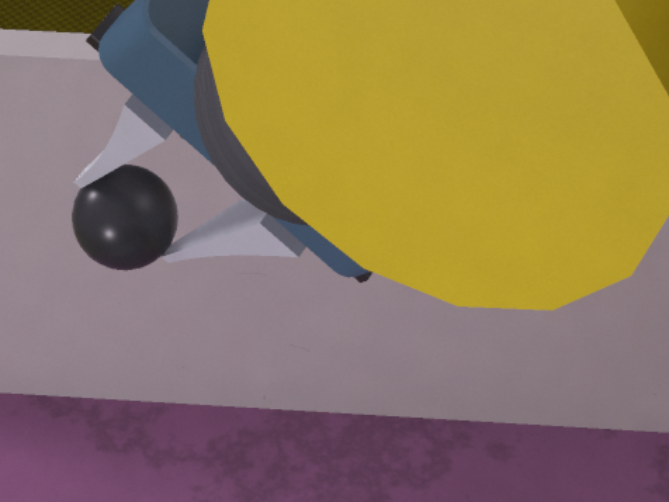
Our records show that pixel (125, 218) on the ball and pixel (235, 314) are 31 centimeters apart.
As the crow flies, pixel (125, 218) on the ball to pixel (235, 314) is 31 centimeters.
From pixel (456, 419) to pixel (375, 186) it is 60.4 centimeters.
